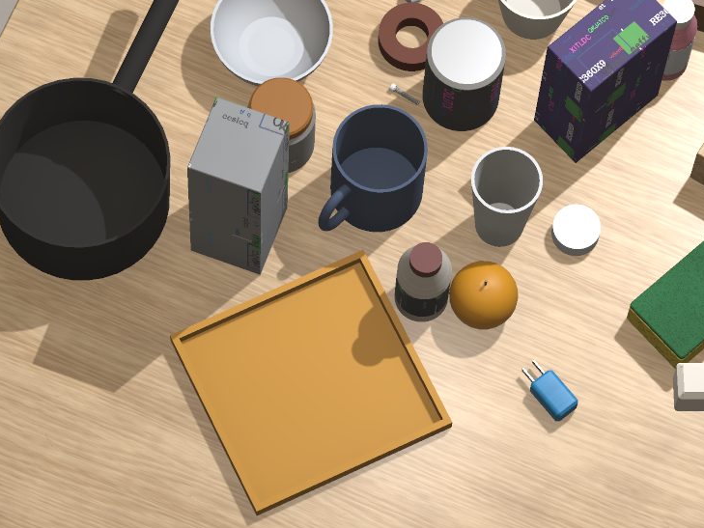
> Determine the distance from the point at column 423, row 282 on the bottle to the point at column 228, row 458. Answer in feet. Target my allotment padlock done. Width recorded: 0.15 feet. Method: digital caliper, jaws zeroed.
Measured in 3D, the distance from the point at column 423, row 282 on the bottle to the point at column 228, row 458 is 0.8 feet.
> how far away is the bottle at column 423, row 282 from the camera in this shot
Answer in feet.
Measured from the camera, the bottle at column 423, row 282 is 11.1 feet away.
